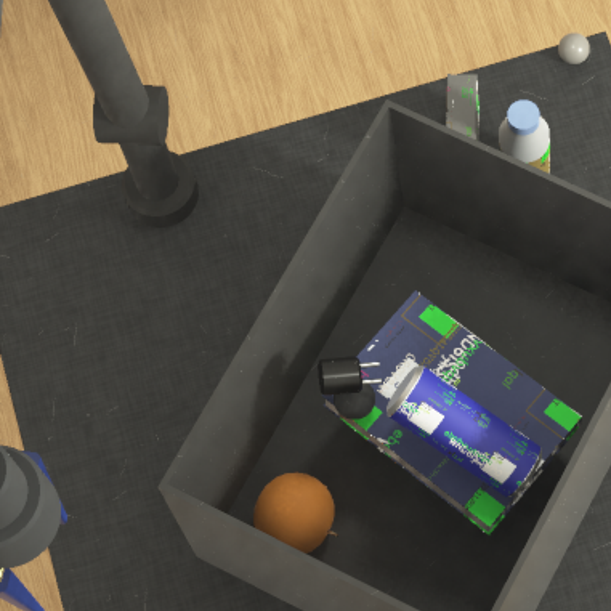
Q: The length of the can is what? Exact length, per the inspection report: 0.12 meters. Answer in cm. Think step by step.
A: Actual size ≈ 12.0 cm, as given
Answer: 12.0 cm
